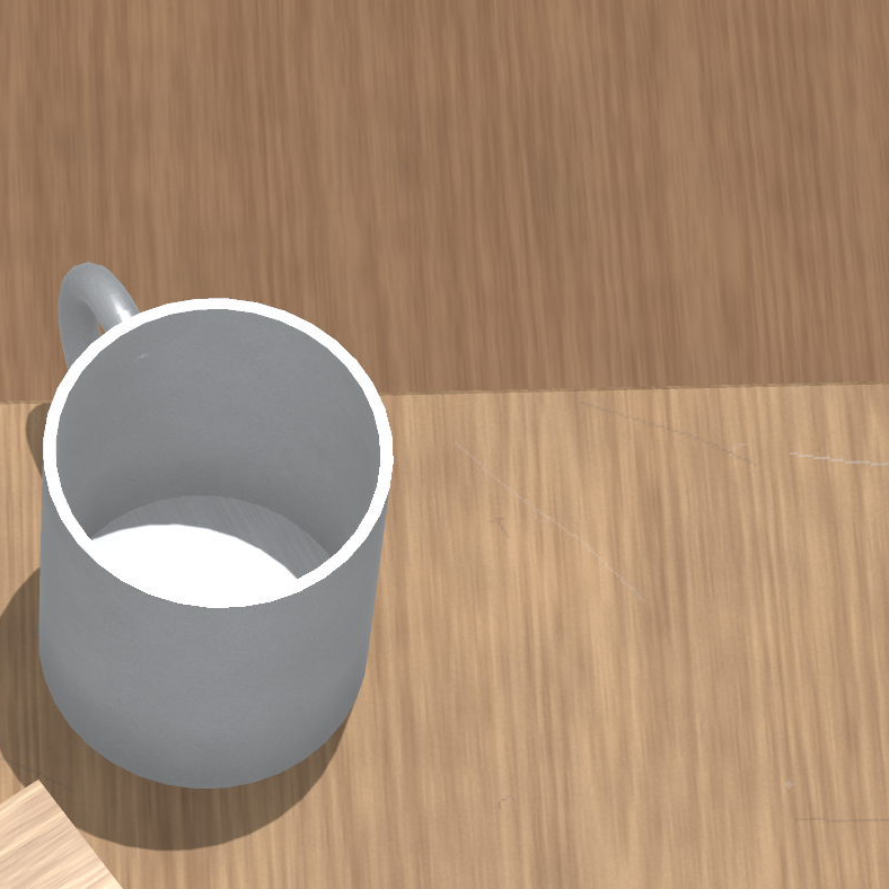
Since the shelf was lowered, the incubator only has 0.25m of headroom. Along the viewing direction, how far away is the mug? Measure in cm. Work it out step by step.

Physical size: about 8.2 cm
Edge pixels: (41, 514), (380, 551)
Size in the image = sqrt((380 - 41)^2 + (551 - 514)^2) = 341 px
Focal length: about 6250 px
Distance from the camera = focal length * physical size / size in the image = 6250 * 8.2 / 341 = 150.3 cm
